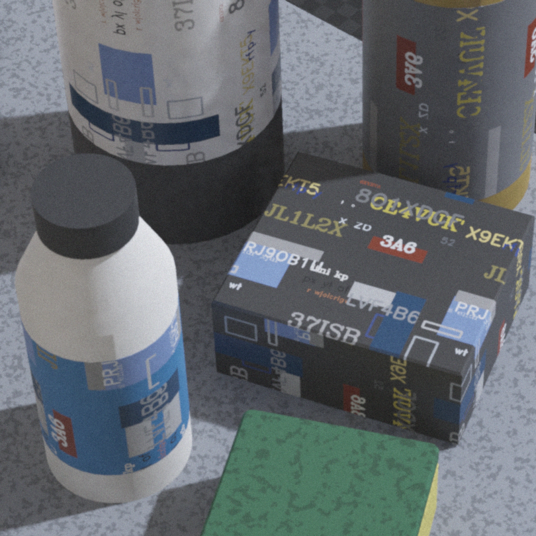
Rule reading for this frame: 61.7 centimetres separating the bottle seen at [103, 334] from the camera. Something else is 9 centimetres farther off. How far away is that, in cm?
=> 70.7 centimetres
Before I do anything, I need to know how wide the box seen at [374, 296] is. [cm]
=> about 9.5 centimetres
